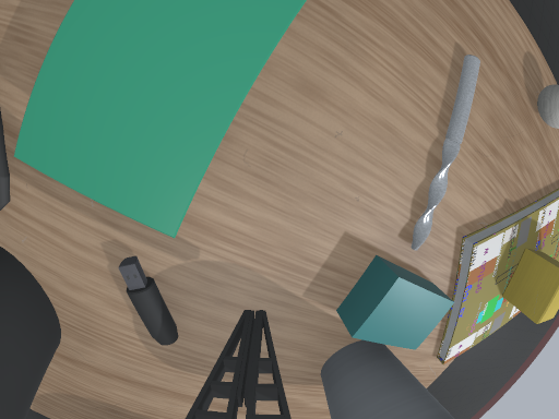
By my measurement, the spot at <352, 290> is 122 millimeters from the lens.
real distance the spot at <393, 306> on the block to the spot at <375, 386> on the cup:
41 millimeters
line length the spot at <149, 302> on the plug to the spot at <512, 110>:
200 millimeters
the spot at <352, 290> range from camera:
122 millimeters
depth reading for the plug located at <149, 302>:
93 millimeters
